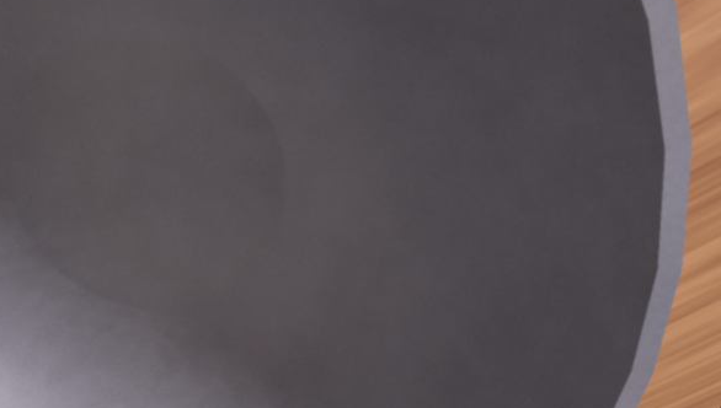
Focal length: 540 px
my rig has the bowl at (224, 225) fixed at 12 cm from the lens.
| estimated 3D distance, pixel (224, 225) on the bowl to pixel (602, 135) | 8 cm |
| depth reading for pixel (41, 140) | 11.1 cm |
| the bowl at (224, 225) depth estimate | 12 cm |
